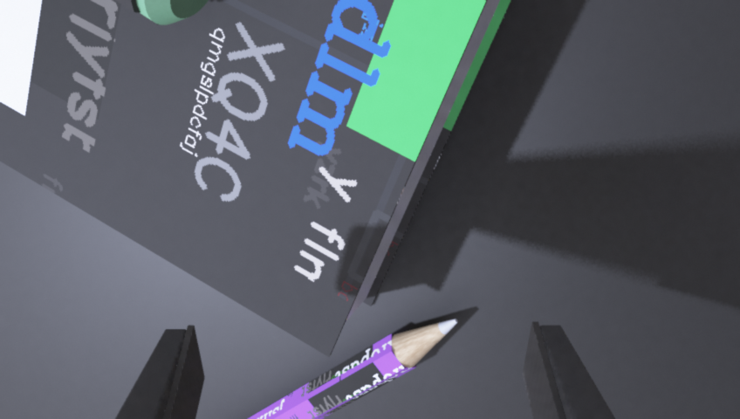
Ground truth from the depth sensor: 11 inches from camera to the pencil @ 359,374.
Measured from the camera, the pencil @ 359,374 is 11 inches away.
